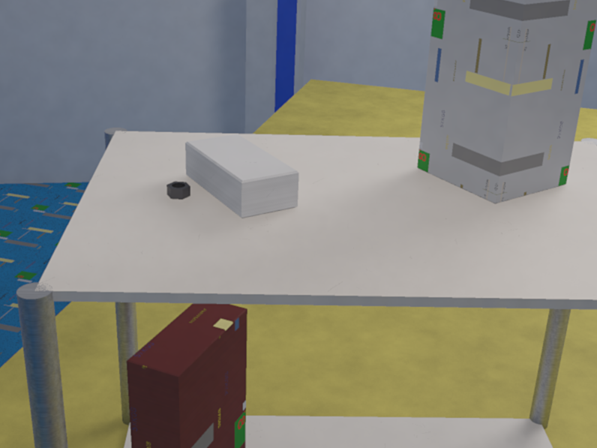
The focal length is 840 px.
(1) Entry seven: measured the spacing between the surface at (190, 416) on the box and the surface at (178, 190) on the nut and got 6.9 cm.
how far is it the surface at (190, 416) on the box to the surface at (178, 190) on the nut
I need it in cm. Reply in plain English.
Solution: I get 6.9 cm.
